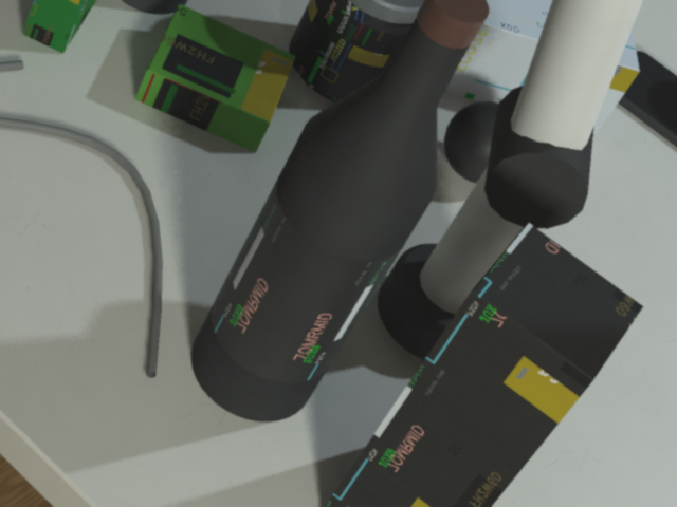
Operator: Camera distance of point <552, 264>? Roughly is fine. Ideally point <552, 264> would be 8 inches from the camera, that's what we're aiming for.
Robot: 34 inches
